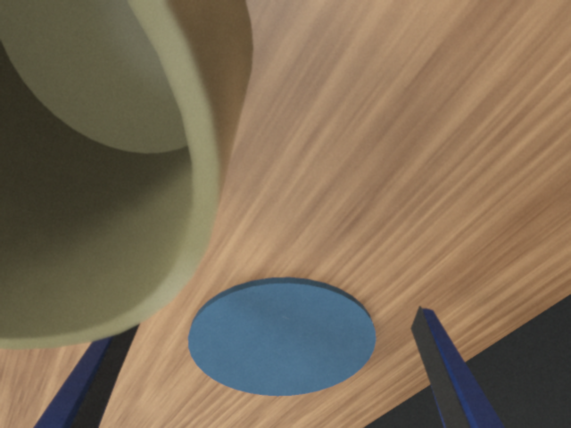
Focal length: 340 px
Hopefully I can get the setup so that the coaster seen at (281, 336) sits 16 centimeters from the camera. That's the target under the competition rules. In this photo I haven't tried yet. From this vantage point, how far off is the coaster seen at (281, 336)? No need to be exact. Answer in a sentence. It's roughly 18 centimeters from the lens.
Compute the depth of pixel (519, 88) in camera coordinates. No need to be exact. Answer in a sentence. I'd estimate 11 centimeters.
